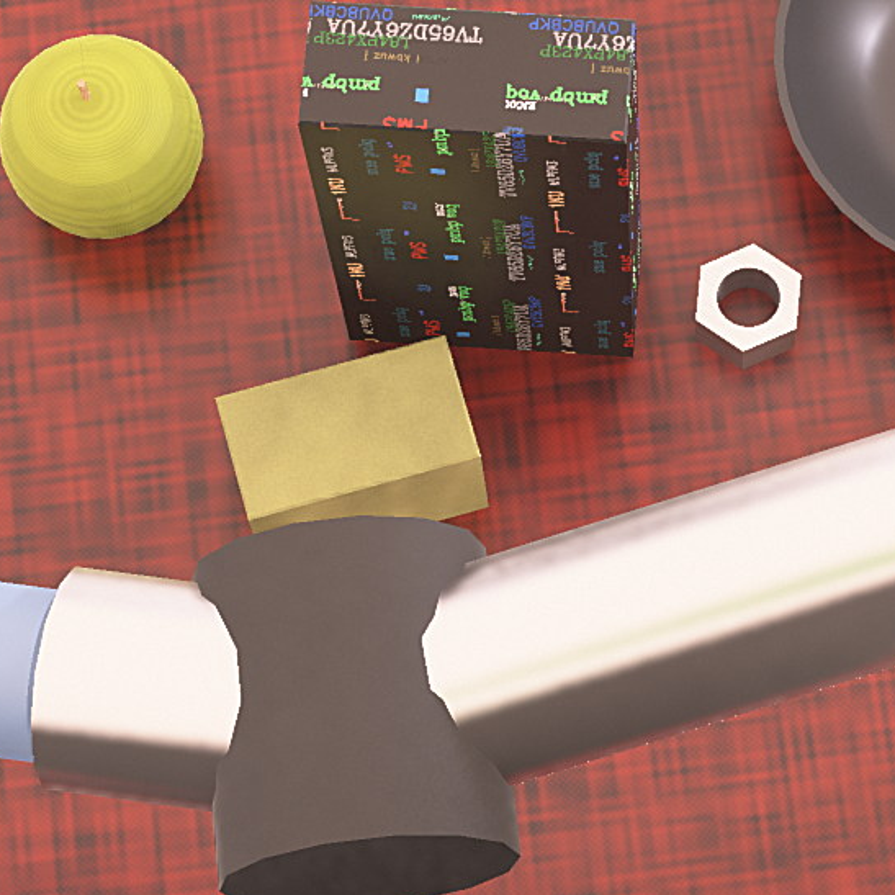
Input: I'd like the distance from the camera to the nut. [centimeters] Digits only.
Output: 115.5
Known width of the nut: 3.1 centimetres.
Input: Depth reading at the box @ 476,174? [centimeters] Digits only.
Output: 101.4
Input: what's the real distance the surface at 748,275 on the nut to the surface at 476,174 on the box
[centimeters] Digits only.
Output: 15.2
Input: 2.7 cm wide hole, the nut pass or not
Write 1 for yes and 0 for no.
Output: 0
